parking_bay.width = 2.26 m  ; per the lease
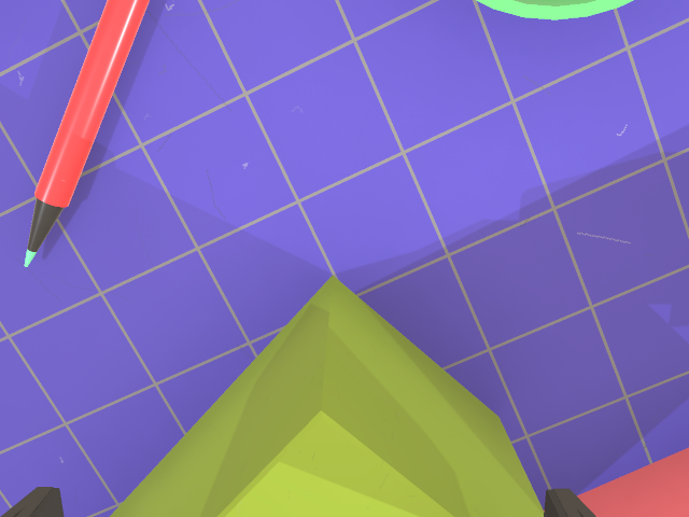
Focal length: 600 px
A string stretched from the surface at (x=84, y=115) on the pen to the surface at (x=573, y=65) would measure 0.14 m.
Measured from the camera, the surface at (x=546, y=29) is 0.17 m away.
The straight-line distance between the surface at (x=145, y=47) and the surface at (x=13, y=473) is 0.15 m.
